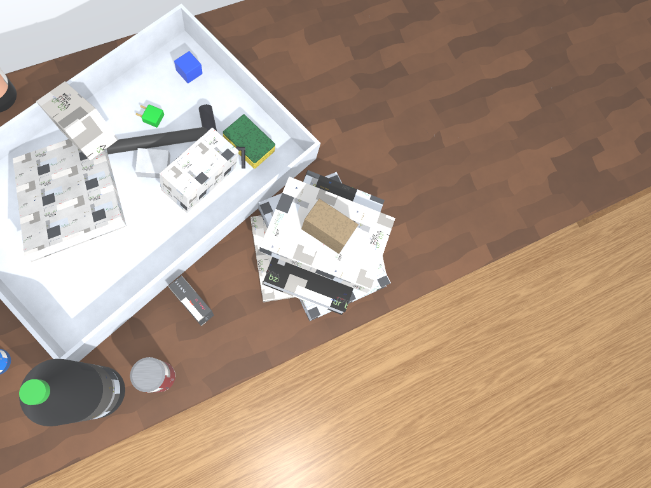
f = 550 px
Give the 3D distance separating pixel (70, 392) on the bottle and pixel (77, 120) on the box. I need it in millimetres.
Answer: 464 millimeters.
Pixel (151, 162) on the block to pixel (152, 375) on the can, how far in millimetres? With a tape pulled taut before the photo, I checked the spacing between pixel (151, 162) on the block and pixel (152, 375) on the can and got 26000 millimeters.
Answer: About 415 millimeters, going by the photo. Is 26000 millimeters a typo?
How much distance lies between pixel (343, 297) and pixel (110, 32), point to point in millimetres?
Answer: 1026 millimeters.
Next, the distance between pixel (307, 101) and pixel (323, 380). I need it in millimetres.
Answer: 926 millimeters.
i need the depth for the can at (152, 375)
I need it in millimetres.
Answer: 854 millimeters.
